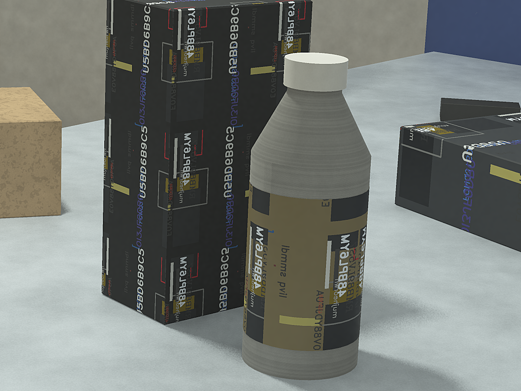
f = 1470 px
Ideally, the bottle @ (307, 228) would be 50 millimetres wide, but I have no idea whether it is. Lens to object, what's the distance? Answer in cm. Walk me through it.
Physical size ≈ 5.7 cm
Endpoints: (248, 213), (366, 219)
Size in the image = √((366 − 248)² + (219 − 213)²) = 118 px
Distance = focal length × physical size ÷ size in the image = 1470 × 5.7 ÷ 118 = 71.0 cm
